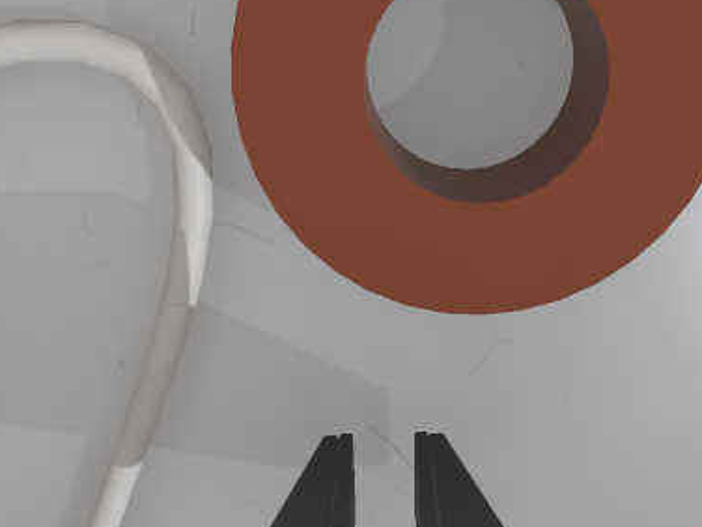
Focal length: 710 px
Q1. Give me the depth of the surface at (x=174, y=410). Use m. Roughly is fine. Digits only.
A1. 0.13

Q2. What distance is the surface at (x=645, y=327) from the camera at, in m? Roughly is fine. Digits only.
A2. 0.12

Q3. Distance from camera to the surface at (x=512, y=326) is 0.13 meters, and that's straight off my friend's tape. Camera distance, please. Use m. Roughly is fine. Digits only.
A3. 0.13

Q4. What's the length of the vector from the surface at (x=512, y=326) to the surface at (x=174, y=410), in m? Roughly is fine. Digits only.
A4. 0.07

